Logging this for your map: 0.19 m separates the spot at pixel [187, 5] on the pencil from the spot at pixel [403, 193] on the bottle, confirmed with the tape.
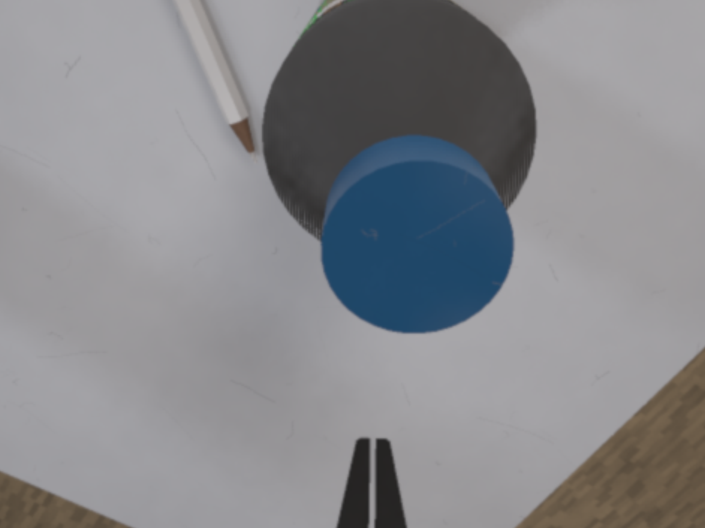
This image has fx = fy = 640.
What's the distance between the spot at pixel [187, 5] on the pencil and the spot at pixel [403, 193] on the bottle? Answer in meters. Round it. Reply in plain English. I get 0.19 m.
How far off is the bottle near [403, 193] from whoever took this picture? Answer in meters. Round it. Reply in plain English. 0.09 m from the camera.
